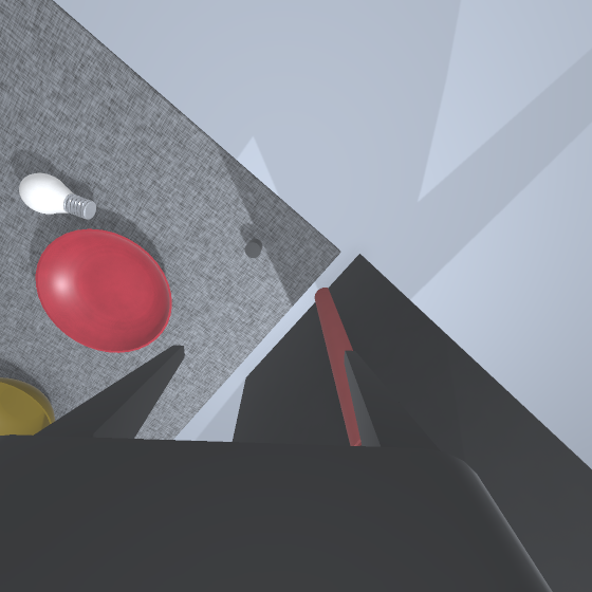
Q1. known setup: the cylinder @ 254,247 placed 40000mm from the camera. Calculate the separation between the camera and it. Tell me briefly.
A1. About 412mm, going by the photo. Is 40000mm a typo?

